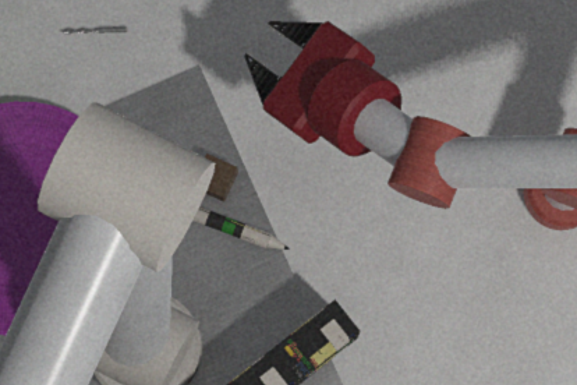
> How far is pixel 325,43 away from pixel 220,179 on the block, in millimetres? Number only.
215
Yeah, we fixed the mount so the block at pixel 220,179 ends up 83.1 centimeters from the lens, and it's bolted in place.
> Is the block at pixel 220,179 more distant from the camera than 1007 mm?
No
